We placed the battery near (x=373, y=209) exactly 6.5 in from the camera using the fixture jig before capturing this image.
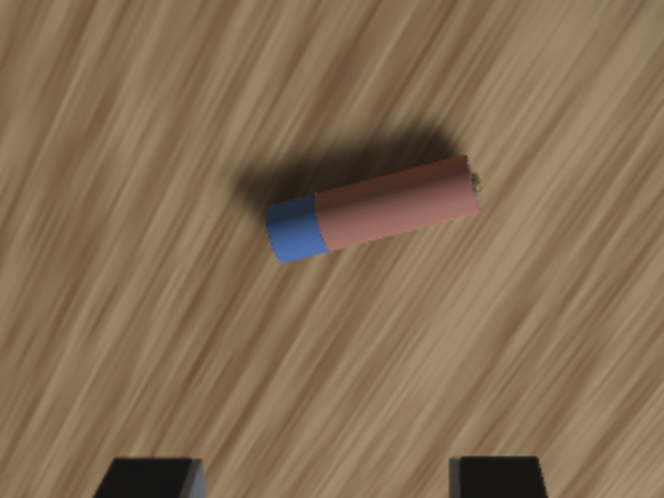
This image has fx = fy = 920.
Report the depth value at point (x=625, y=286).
7.1 in
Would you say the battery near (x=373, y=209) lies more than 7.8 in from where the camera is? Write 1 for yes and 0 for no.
0
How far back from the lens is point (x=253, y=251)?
7.2 in
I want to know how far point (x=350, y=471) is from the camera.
8 in
